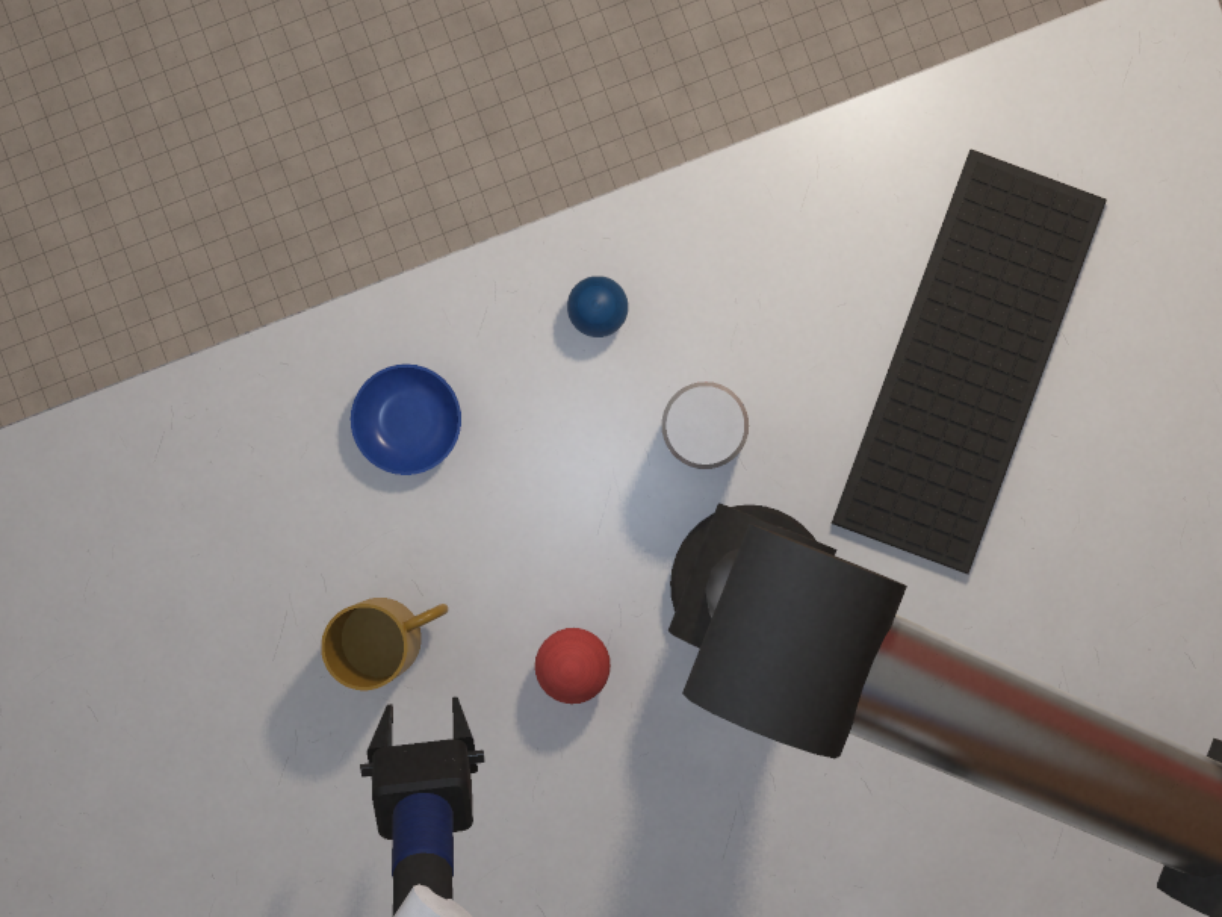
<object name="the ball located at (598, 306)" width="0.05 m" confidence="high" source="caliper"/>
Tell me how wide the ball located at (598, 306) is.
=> 0.05 m.
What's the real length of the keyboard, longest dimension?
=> 0.34 m.
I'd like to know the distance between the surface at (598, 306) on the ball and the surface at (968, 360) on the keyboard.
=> 0.32 m.
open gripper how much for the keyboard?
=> 0.12 m.
